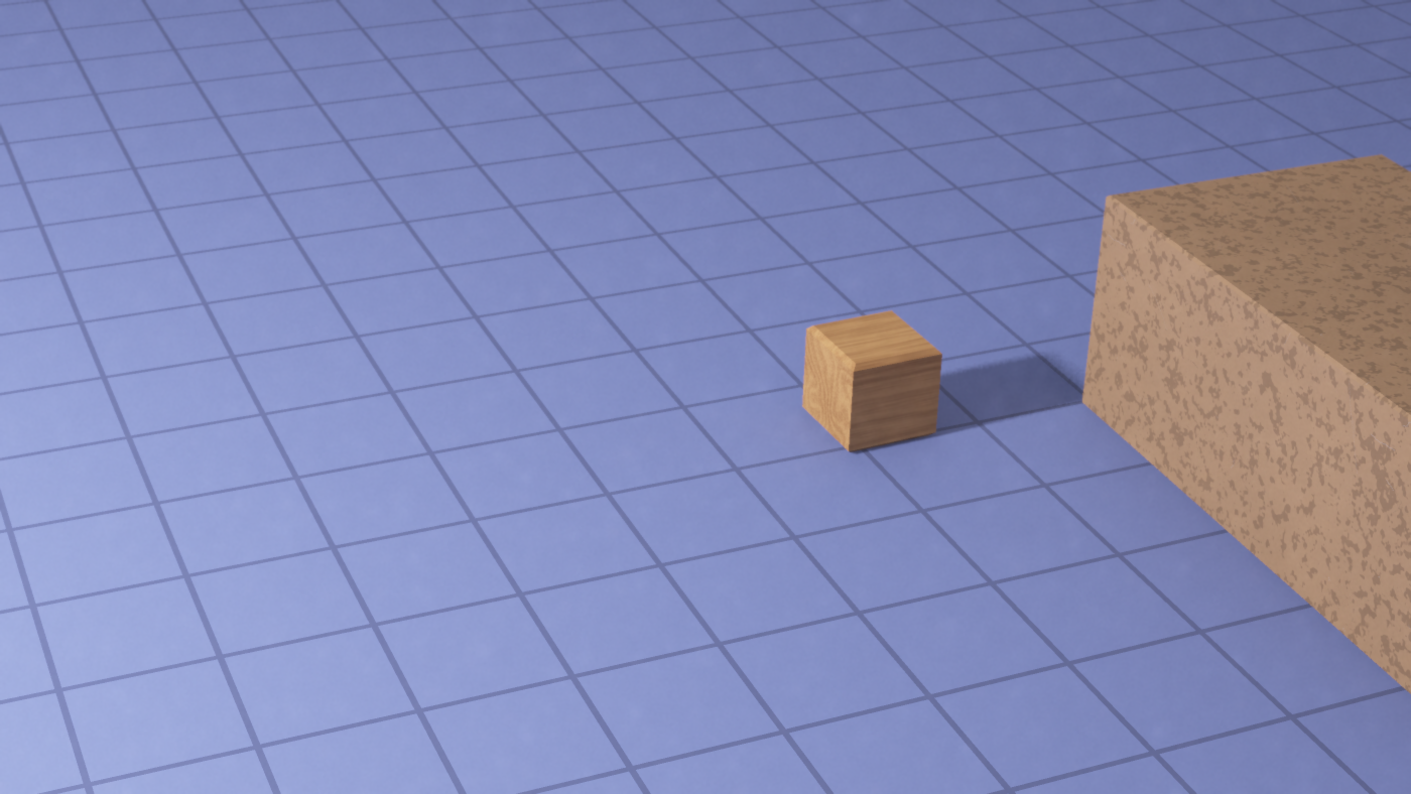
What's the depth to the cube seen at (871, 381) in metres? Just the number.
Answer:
0.628
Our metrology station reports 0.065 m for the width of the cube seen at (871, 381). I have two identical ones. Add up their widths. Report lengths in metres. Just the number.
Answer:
0.13
